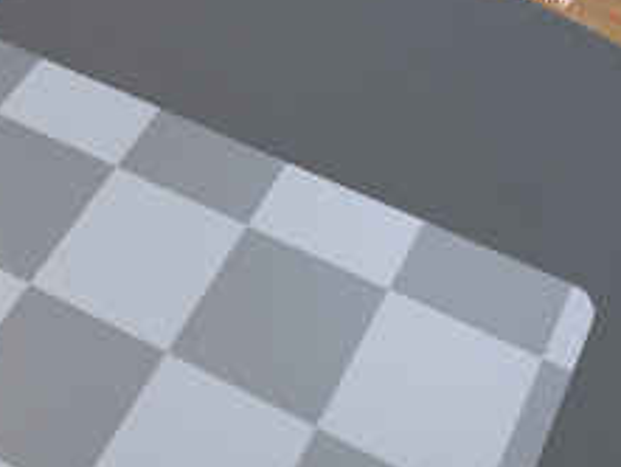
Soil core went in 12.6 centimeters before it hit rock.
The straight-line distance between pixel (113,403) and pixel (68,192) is 8.5 centimeters.
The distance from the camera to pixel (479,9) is 37.1 centimeters.
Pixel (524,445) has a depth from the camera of 27.5 centimeters.
